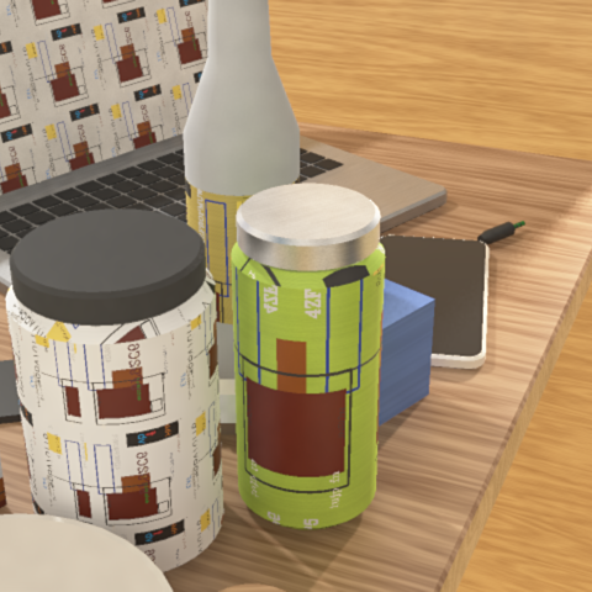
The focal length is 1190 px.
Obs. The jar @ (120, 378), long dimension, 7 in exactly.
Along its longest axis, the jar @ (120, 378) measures 7 in.
